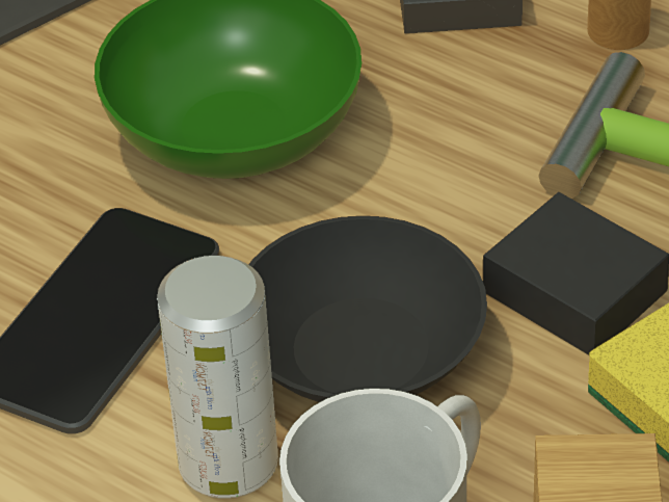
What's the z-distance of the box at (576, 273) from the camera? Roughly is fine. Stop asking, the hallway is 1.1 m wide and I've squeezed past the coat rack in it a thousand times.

about 1.4 m

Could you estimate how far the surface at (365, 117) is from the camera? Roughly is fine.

about 1.5 m

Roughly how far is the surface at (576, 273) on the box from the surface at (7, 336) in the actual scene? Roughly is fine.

about 0.3 m

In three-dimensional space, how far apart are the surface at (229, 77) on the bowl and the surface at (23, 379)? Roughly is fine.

about 0.3 m

